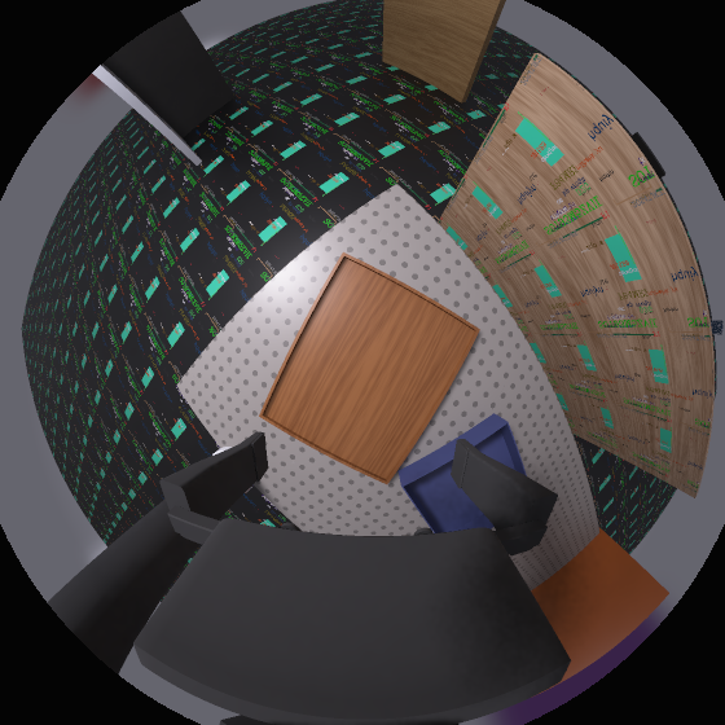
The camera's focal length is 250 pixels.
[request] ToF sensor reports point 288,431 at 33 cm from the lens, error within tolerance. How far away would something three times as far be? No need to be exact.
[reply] It works out to 99 cm.
